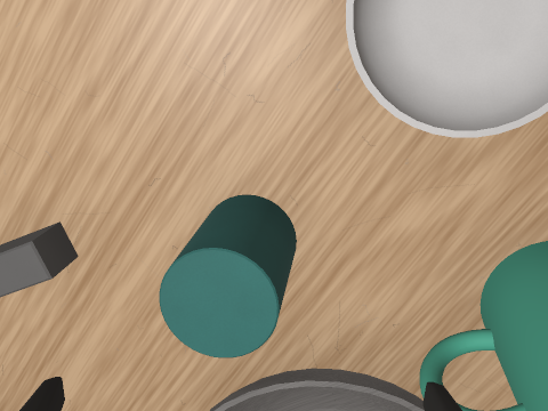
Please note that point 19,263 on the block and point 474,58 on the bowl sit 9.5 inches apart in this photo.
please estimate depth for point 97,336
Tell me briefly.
The depth is 13.1 inches.
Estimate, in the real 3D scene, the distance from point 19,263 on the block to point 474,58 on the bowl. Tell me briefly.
Straight line: 9.5 inches.
